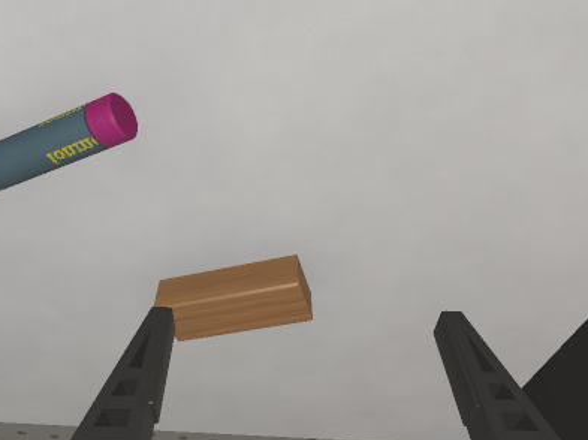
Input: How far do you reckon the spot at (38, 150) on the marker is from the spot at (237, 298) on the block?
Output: Just about 10.5 cm.
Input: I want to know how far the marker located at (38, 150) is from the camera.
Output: The camera is 16.3 cm from the marker located at (38, 150).
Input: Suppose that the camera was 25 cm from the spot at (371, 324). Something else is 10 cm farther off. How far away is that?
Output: It works out to 35 cm.
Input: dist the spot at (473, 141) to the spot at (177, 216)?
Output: I get 11.8 cm.
